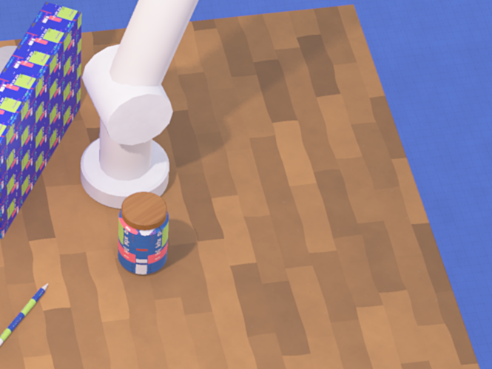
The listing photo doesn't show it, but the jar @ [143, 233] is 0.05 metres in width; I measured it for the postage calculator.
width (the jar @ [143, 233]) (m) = 0.05
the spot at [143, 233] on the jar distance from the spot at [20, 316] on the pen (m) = 0.15
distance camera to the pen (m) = 2.63
